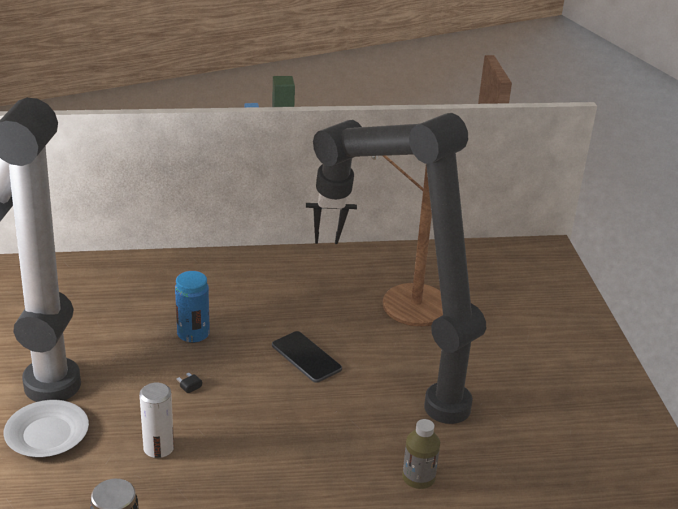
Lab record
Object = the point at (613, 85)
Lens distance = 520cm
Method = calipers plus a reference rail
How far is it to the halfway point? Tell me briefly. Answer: It works out to 260cm.
